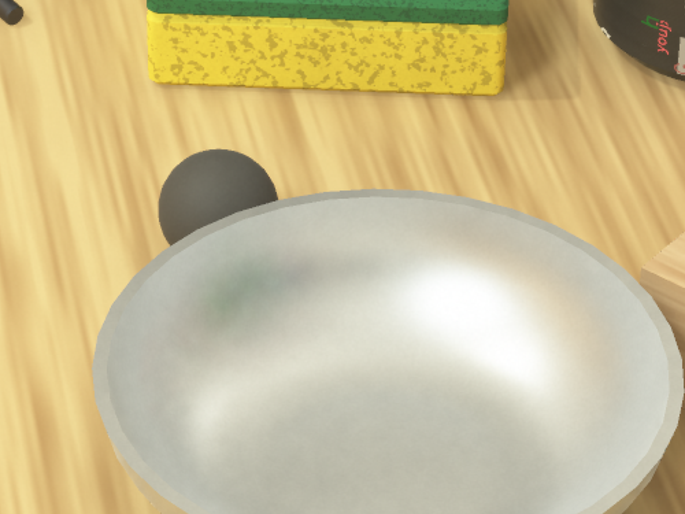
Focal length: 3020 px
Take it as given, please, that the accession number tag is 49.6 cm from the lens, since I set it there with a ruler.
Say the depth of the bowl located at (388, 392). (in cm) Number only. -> 65.9
